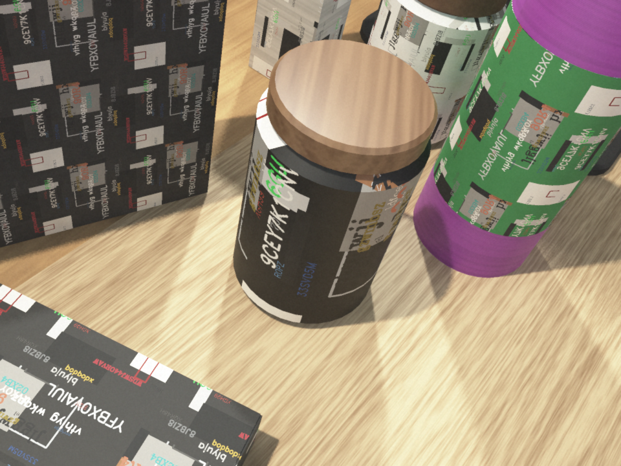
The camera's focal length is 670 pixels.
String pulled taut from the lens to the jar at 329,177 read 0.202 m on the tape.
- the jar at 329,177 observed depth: 0.202 m
